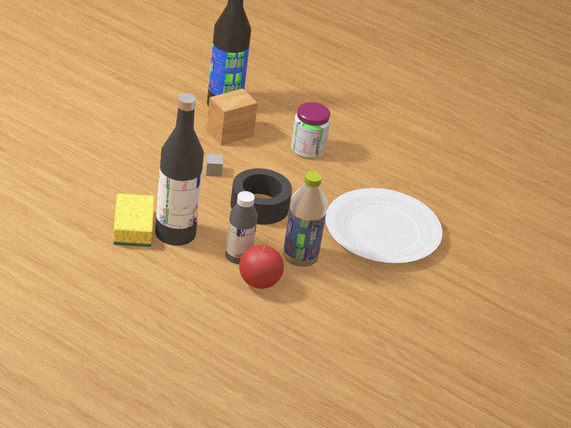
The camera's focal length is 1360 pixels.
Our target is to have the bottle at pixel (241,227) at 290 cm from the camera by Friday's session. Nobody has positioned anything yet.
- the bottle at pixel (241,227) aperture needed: 5 cm
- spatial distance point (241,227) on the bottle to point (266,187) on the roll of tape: 23 cm
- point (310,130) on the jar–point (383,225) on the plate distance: 25 cm
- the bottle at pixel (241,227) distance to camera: 242 cm
